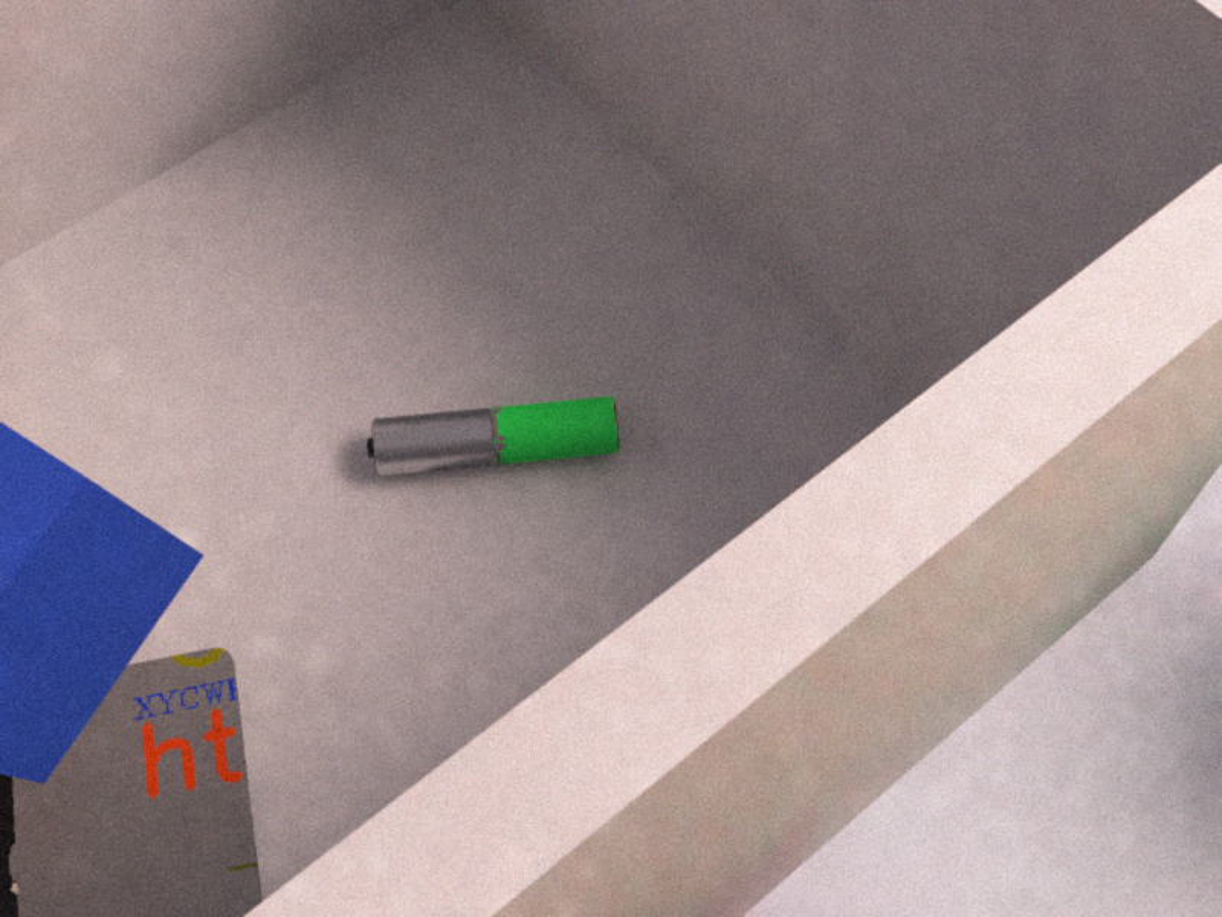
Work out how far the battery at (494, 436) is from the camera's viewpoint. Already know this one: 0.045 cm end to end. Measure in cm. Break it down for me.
0.045 cm can't be right, so I'll go by the picture.
True span: about 4.5 cm
Endpoints: (367, 448), (618, 424)
Apparent span = sqrt((618 - 367)^2 + (448 - 424)^2) = 252 px
Focal length: about 1560 px
Distance from the camera = focal length * true span / apparent span = 1560 * 4.5 / 252 = 27.9 cm
